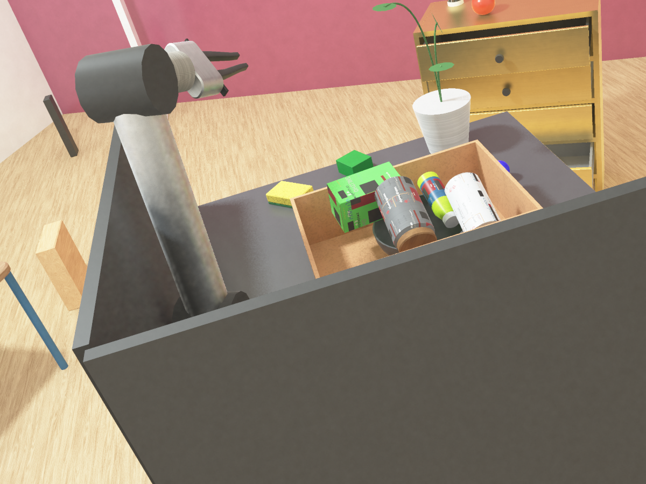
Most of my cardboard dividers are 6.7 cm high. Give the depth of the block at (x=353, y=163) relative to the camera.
About 166 cm from the camera.
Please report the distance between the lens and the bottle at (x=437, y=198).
132.2 cm or so.
